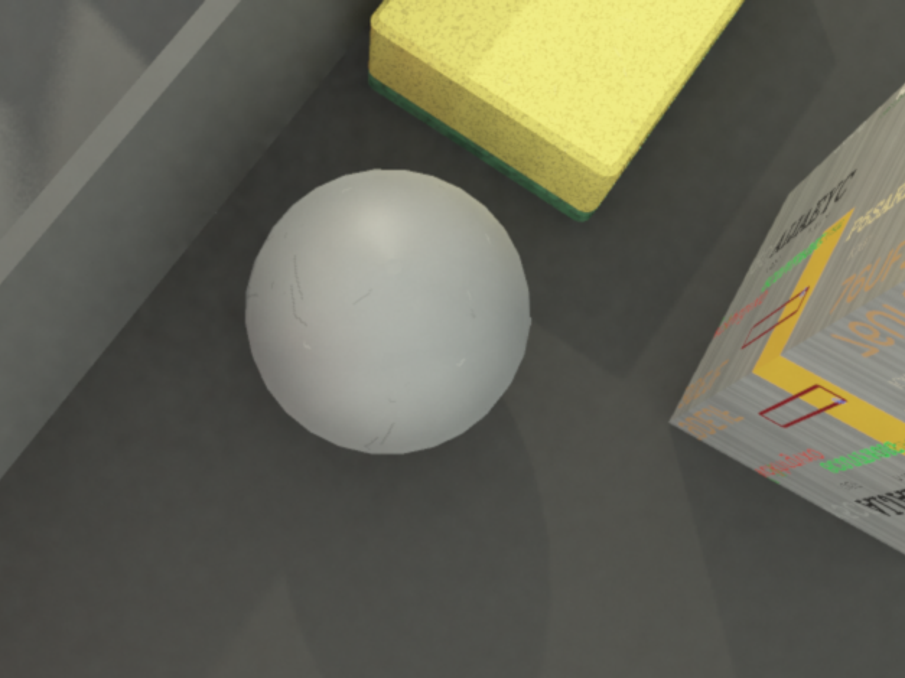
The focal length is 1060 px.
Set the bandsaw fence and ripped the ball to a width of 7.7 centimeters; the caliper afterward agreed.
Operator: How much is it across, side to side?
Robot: 7.7 centimeters
